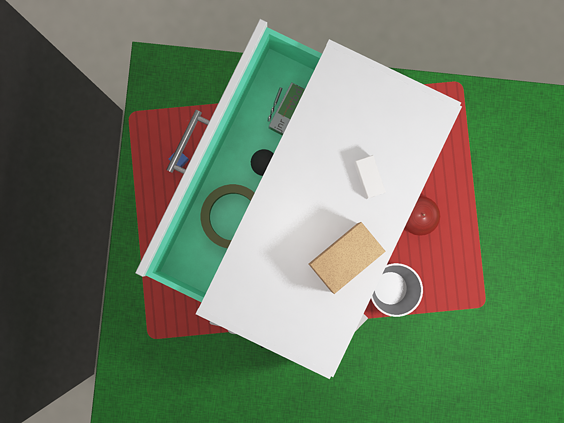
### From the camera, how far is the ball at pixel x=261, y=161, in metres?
1.38 m

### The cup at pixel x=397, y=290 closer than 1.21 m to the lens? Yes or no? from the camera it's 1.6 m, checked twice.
No

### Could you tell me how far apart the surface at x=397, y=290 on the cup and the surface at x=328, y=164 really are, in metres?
0.37 m

